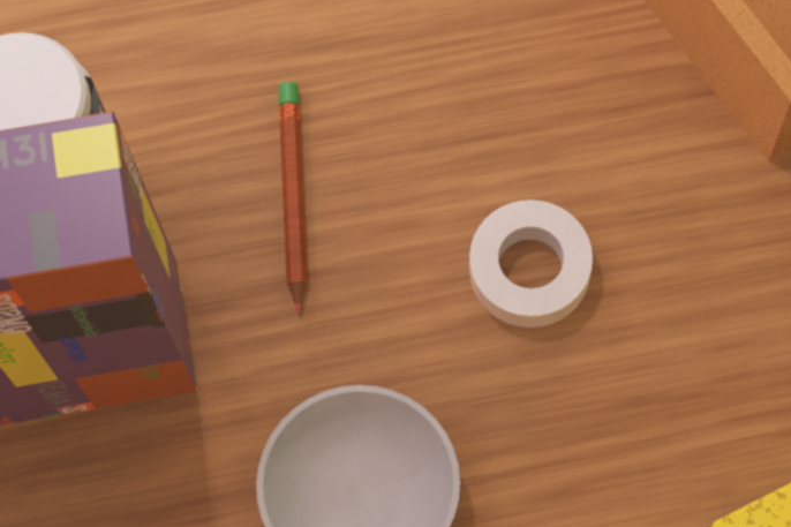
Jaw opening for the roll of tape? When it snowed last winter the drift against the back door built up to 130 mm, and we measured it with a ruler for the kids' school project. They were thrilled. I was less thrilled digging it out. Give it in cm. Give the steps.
Depth ≈ 96.9 cm
Endpoints: (469, 264), (590, 264)
Size in the image = 590 − 469 = 121 px
Focal length ≈ 2010 px
Actual size = depth × size in the image ÷ focal length = 96.9 × 121 ÷ 2010 = 5.8 cm
